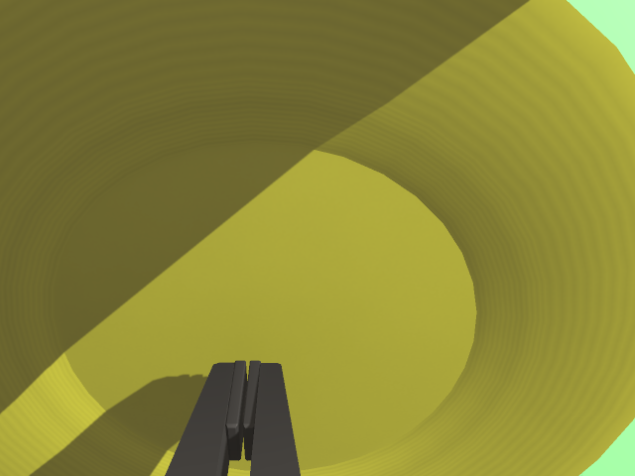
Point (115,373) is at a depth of 11.7 centimeters.
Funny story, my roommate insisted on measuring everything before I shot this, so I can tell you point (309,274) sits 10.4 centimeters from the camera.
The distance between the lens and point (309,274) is 10.4 centimeters.
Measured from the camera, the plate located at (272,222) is 9.7 centimeters away.
